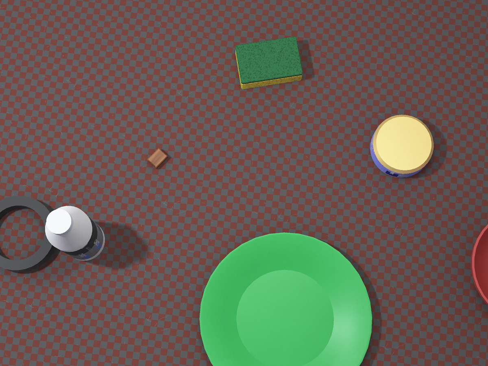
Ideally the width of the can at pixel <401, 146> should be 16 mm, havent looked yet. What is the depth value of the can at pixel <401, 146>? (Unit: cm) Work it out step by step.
Real size: about 8.8 cm
Opposite edges: (379, 168), (424, 123)
Apparent size = sqrt((424 - 379)^2 + (168 - 123)^2) = 64 px
Focal length: about 850 px
Depth = focal length * real size / apparent size = 850 * 8.8 / 64 = 116.9 cm
